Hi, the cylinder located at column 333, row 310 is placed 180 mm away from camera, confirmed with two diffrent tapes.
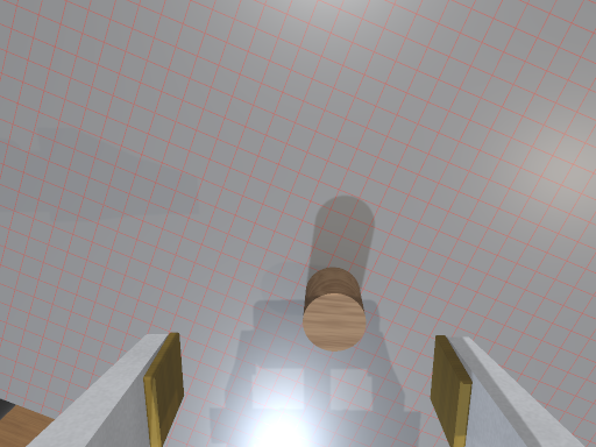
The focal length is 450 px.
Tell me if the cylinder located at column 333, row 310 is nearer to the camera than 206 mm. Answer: yes
